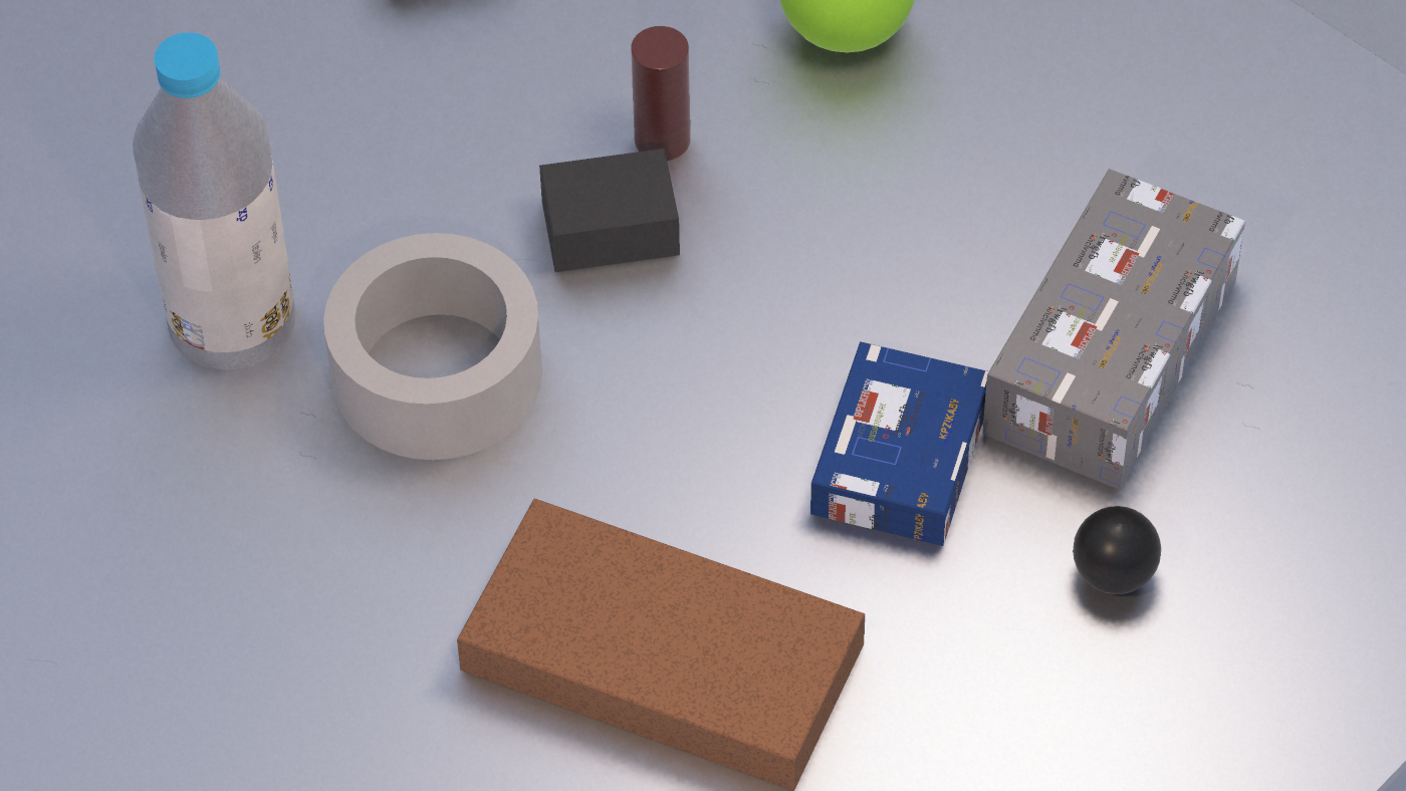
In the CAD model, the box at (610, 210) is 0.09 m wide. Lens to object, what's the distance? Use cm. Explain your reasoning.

Physical size ≈ 9.0 cm (from the question)
Opposite edges: (545, 219), (675, 201)
Size in the image = √((675 − 545)² + (219 − 201)²) = 131 px
Focal length ≈ 4020 px
Distance from the camera = focal length × physical size / size in the image = 4020 × 9.0 / 131 = 276.2 cm
